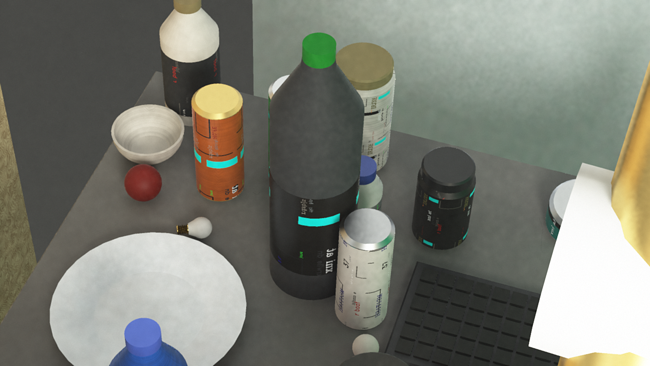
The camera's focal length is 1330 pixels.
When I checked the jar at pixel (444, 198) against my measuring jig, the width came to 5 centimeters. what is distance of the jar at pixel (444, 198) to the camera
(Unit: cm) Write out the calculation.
Actual size = 5.0 cm (given)
Endpoints: (415, 194), (472, 202)
Apparent size = √((472 - 415)² + (202 - 194)²) = 58 px
Distance = focal length · actual size / apparent size = 1330 · 5.0 / 58 = 114.7 cm
